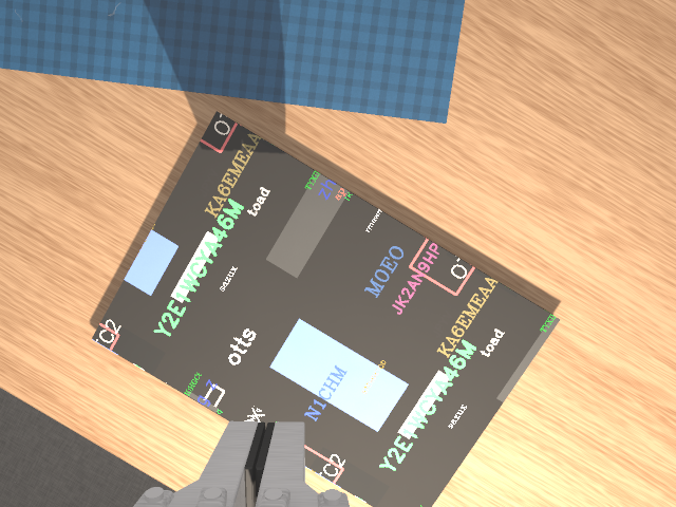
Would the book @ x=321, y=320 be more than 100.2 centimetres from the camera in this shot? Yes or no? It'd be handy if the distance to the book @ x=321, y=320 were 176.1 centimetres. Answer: No.
